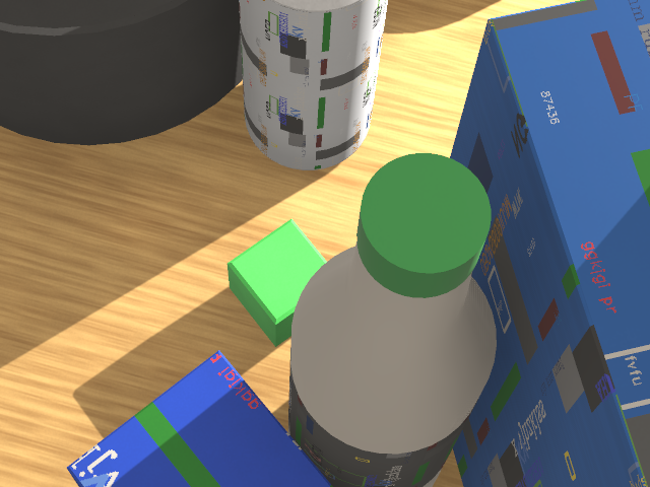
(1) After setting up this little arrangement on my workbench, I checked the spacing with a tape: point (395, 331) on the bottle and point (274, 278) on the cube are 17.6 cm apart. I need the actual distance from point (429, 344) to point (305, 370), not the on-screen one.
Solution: About 4.8 cm.
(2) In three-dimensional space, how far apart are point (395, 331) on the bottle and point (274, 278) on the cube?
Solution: 17.6 cm.
